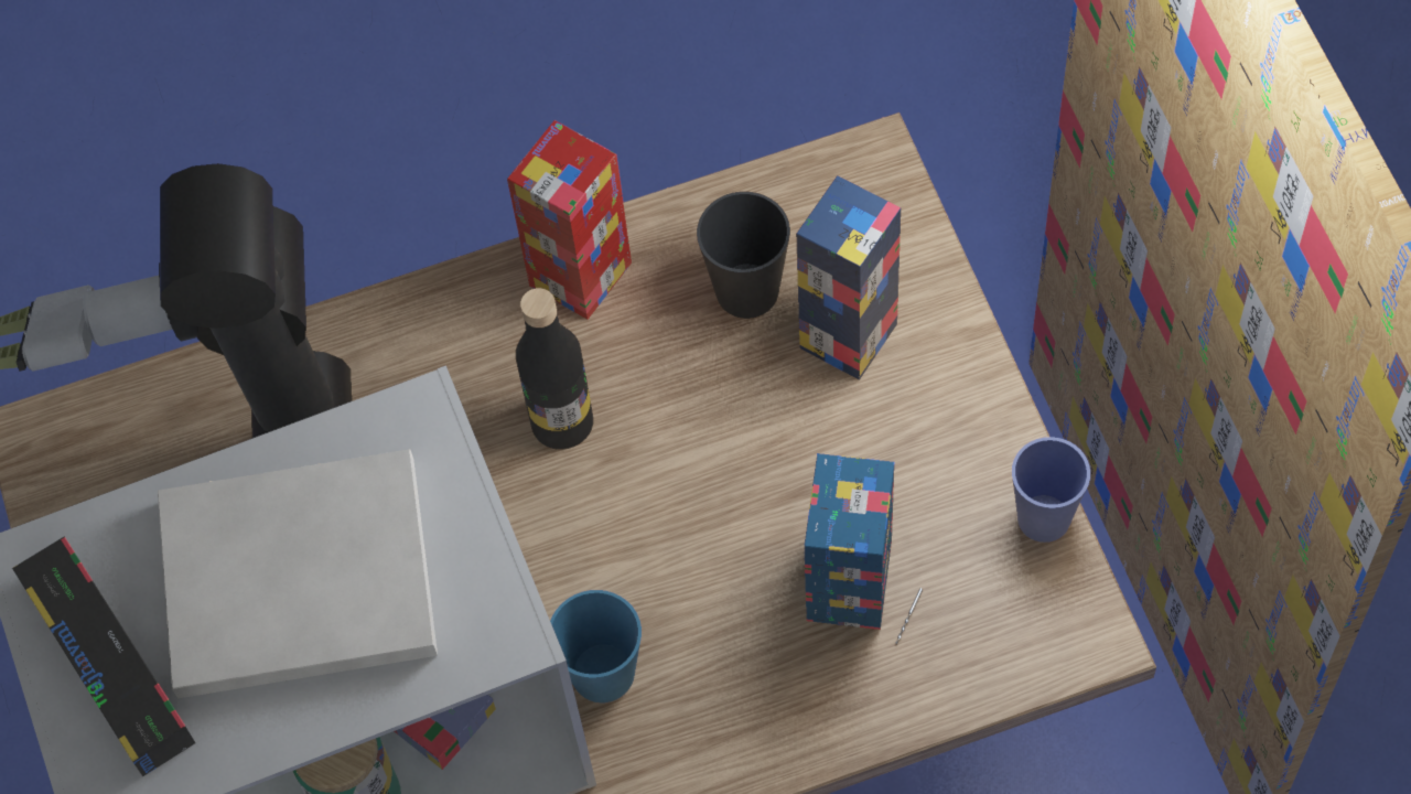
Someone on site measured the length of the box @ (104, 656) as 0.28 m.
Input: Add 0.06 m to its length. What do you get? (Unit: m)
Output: 0.34 m.
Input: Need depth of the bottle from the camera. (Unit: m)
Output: 3.39 m.
